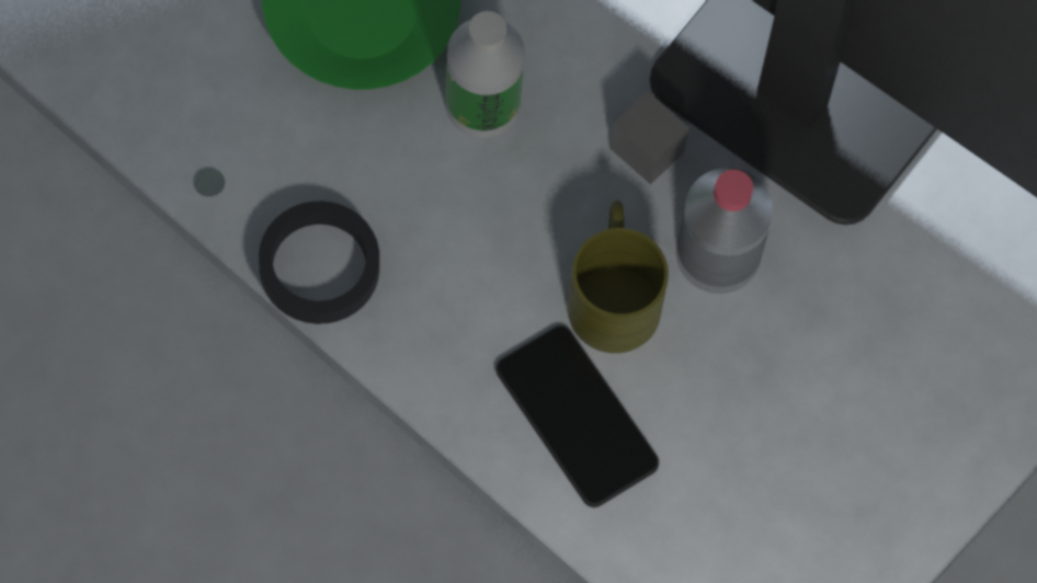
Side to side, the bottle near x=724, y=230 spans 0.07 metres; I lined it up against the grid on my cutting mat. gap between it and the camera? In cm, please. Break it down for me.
Physical size ≈ 7.0 cm, as given
Edges: (682, 220), (765, 241)
Size in the image = √((765 - 682)² + (241 - 220)²) = 86 px
Focal length ≈ 3700 px
Depth = focal length × physical size / size in the image = 3700 × 7.0 / 86 = 301.2 cm
